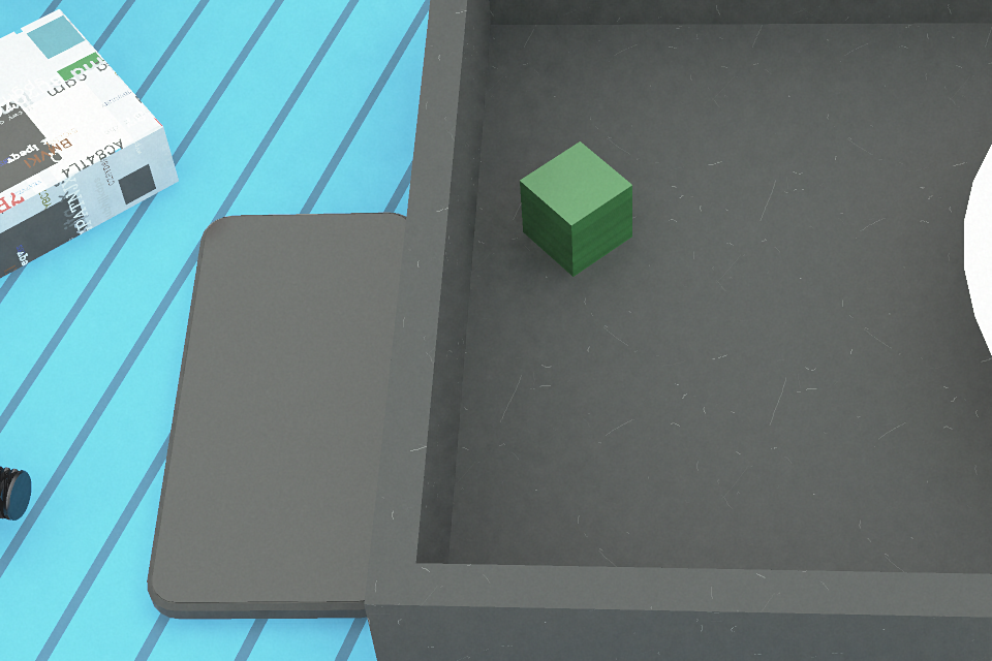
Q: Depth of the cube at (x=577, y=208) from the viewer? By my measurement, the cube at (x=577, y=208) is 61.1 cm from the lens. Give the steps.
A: Distance = 61.1 cm (from the question)
Answer: 61.1 cm
